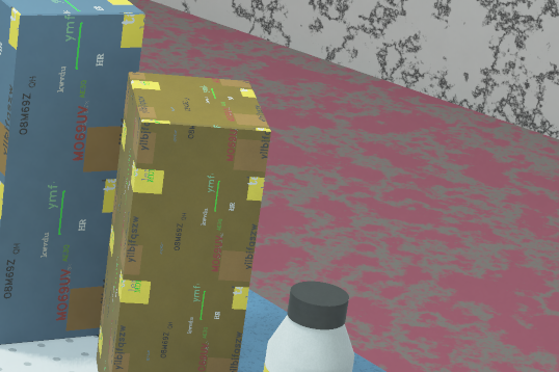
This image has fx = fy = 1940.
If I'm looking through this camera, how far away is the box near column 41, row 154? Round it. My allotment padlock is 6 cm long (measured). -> 108 cm
